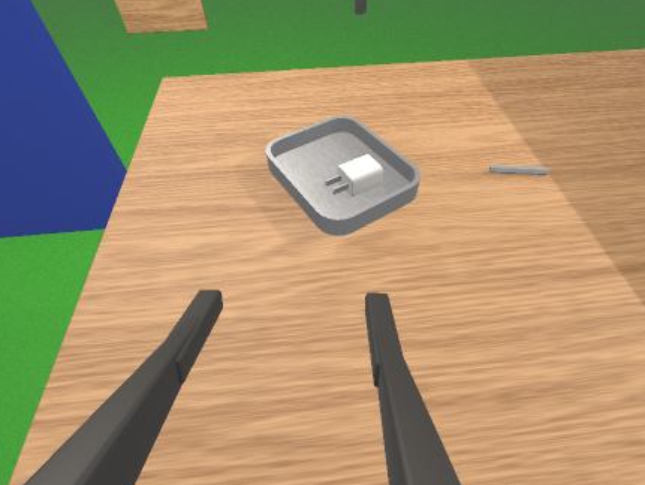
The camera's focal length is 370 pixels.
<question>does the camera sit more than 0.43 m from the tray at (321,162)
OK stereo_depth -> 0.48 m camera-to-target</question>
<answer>Yes</answer>
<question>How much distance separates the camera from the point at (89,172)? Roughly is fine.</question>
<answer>1.68 m</answer>
